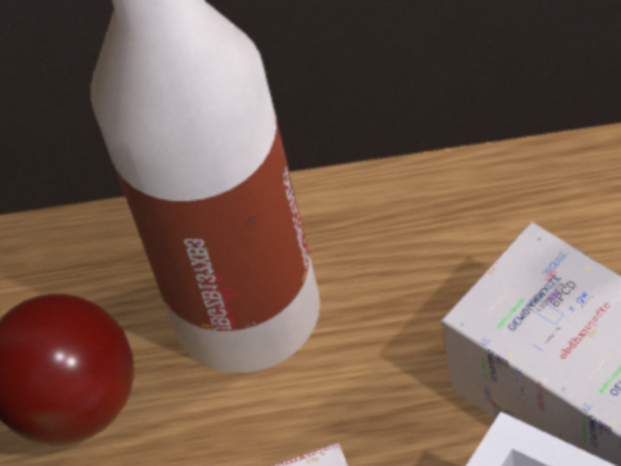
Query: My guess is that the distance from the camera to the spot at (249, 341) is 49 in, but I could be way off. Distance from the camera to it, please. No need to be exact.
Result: 41 in
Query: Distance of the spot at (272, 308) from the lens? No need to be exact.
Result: 40 in
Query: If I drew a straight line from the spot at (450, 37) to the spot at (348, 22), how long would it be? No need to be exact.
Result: 3 in
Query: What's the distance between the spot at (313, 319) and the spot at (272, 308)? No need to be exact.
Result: 2 in
